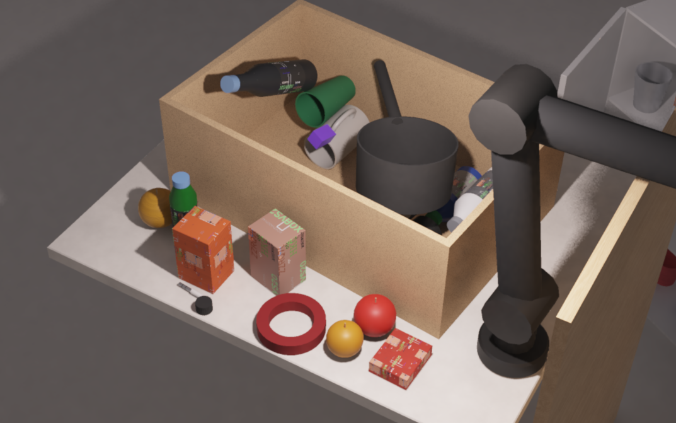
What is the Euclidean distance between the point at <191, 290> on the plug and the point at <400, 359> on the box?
Around 0.39 metres
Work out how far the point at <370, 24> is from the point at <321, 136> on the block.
Around 1.86 metres
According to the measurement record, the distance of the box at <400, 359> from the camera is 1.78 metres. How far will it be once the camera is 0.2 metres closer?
1.58 metres
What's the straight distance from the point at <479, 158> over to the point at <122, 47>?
Around 1.93 metres
